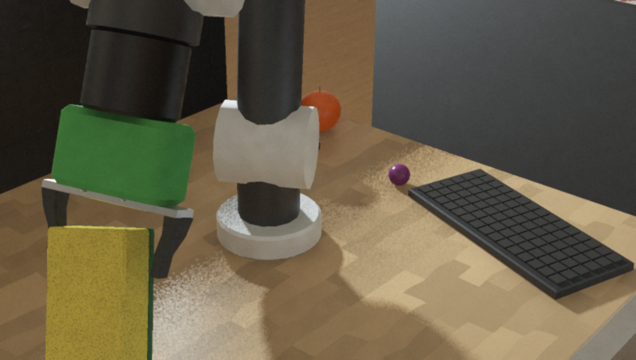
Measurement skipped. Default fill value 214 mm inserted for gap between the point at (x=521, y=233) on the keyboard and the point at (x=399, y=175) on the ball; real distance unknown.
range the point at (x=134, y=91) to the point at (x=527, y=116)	1275 mm.
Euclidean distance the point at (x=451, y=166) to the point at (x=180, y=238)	852 mm.
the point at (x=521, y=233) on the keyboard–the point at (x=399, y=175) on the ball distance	213 mm.
